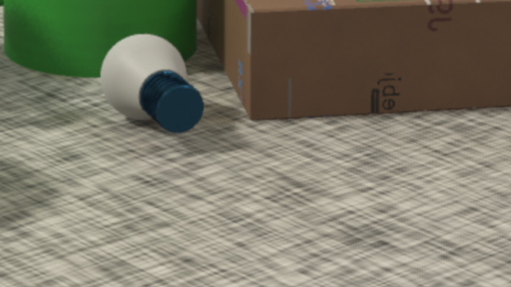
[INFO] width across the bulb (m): 0.028
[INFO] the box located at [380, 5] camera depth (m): 0.771
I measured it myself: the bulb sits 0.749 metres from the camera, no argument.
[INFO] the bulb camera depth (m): 0.749
